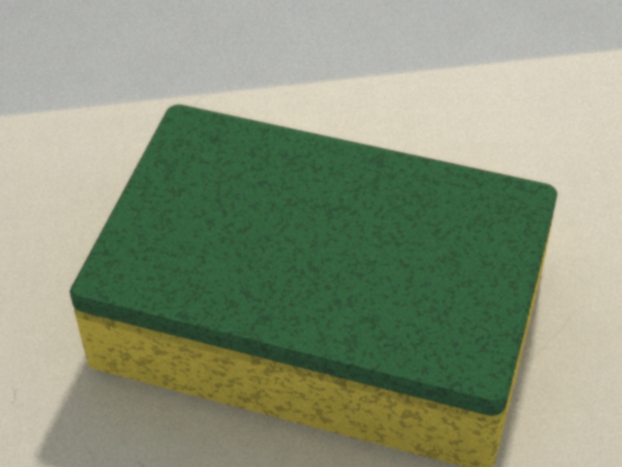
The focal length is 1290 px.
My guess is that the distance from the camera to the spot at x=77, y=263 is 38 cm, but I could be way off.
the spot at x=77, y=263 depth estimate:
35 cm.
